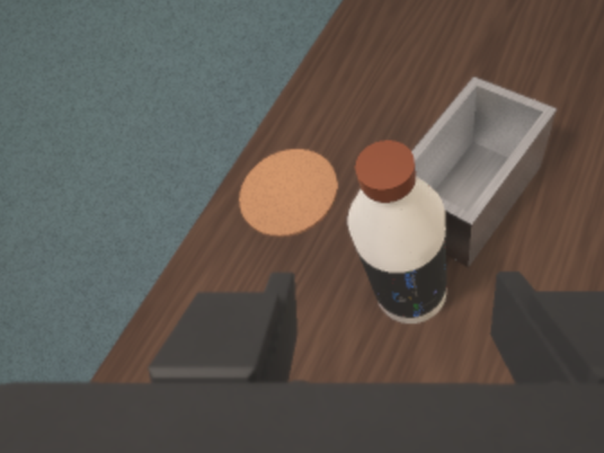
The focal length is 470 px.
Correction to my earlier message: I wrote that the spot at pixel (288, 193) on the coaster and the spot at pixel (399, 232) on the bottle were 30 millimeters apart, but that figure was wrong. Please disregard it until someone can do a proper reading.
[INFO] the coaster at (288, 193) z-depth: 459 millimeters.
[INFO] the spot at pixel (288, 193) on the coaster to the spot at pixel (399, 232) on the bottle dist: 218 millimeters.
